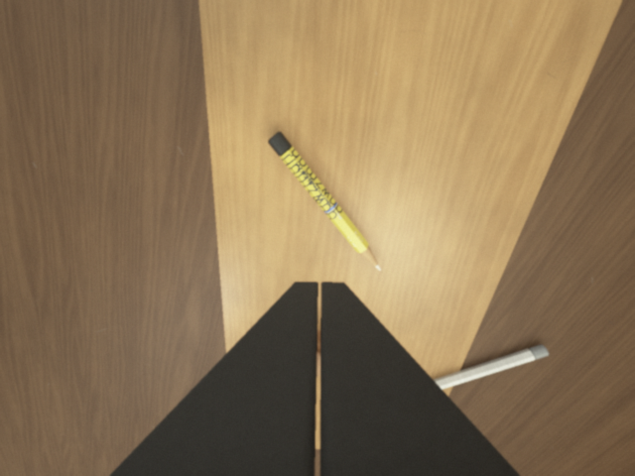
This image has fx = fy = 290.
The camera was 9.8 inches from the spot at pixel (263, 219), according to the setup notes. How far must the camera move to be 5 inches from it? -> 4.8 inches
